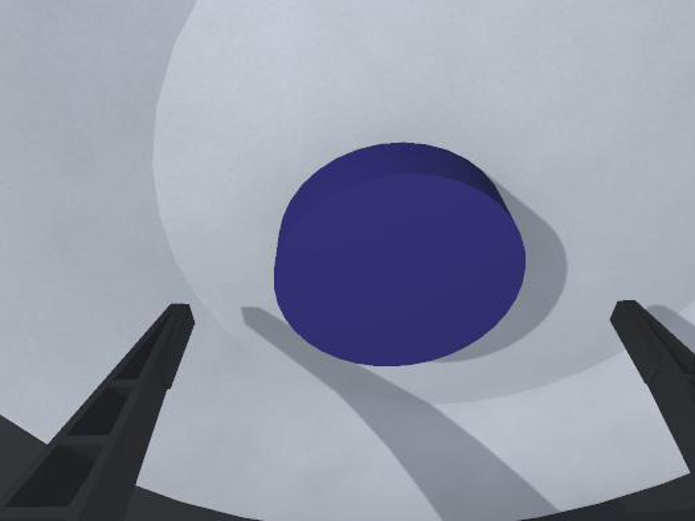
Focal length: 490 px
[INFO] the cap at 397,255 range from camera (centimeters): 11
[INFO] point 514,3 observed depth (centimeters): 9
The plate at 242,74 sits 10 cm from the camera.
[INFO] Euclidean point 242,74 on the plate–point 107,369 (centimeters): 9
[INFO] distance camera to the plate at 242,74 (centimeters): 10
